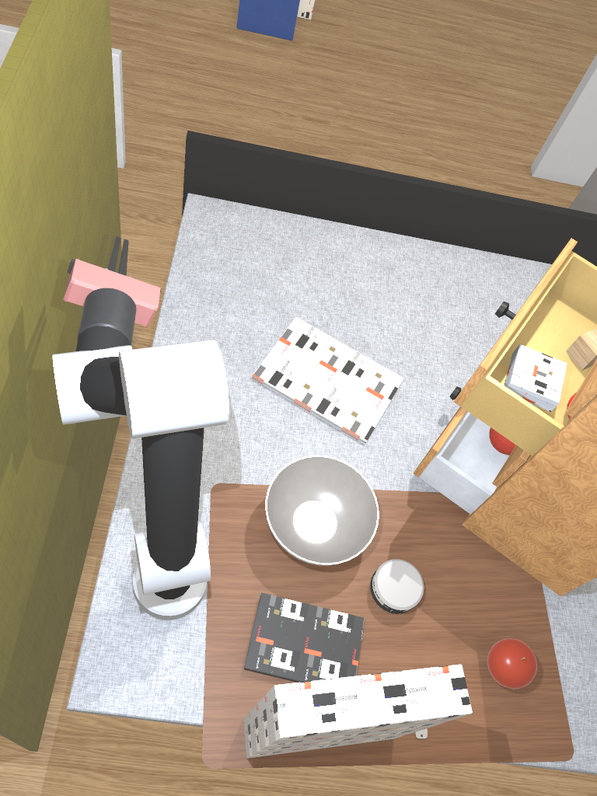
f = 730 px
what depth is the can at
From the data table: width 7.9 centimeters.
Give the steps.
Actual size ≈ 7.9 cm (given)
Edges: (378, 568), (415, 605)
Size in the image = √((415 - 378)² + (605 - 568)²) = 52 px
Distance from the camera = focal length × actual size / size in the image = 730 × 7.9 / 52 = 110.9 cm
